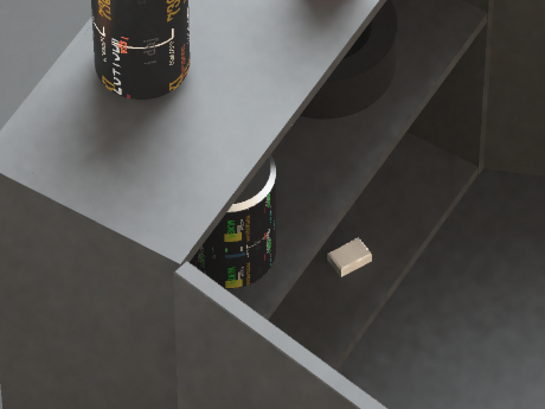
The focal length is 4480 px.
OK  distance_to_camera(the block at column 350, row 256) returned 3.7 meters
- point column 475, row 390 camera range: 3.7 meters
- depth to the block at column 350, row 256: 3.7 meters
